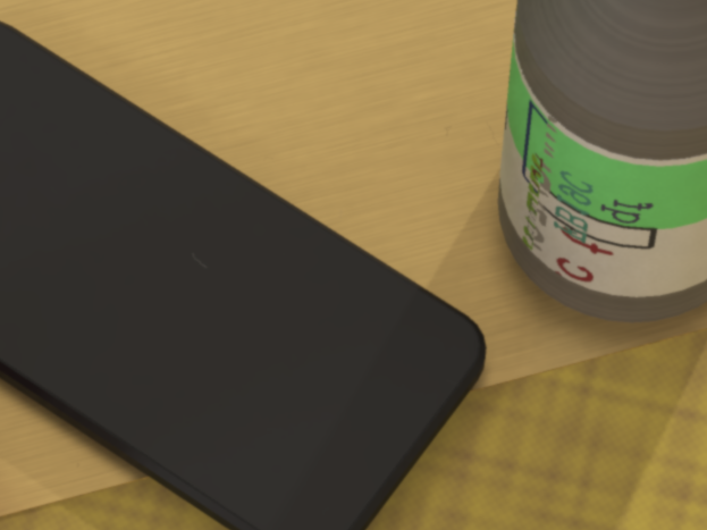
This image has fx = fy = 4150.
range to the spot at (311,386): 984 mm
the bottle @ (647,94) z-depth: 905 mm
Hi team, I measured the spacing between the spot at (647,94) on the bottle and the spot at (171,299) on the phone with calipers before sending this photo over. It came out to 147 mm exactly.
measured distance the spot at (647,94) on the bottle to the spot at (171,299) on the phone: 147 mm
